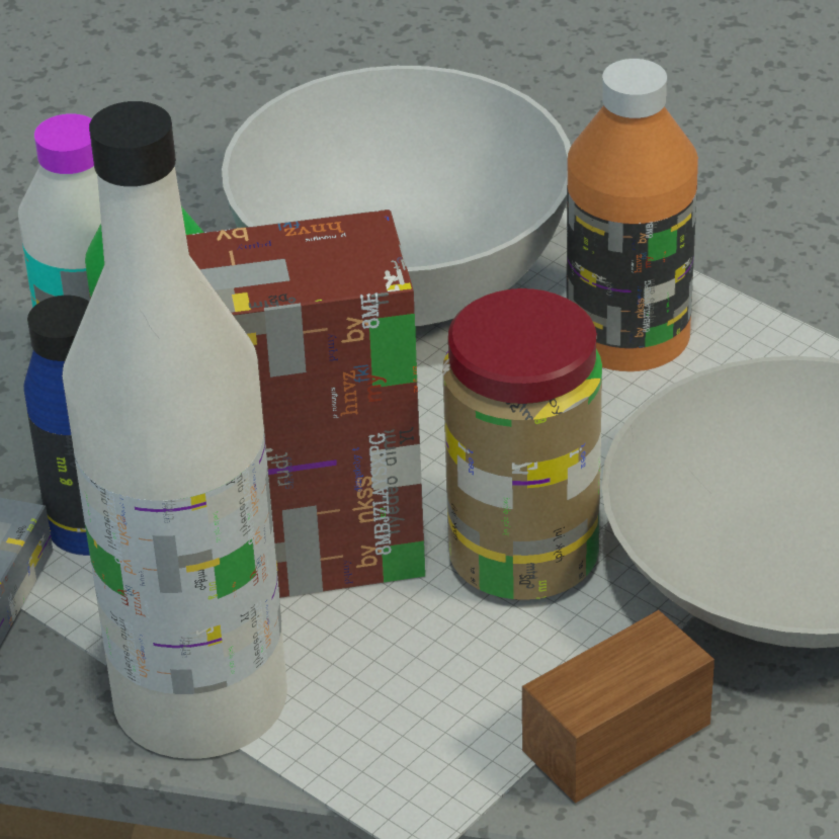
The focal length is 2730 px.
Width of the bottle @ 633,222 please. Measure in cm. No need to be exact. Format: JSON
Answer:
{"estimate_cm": 6}
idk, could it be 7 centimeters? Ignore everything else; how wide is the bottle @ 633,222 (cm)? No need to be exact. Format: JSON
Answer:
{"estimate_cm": 6}
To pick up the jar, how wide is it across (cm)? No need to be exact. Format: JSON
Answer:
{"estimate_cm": 7}
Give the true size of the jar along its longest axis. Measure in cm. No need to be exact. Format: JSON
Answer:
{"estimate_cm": 14}
